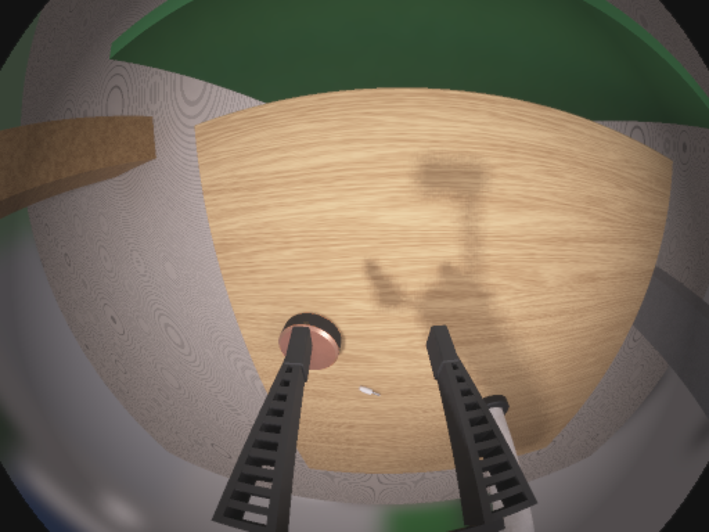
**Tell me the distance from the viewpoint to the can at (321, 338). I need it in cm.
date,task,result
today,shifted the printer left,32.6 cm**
Approximately 30.9 cm.

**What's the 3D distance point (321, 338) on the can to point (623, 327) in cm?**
It comes to 62.5 cm.

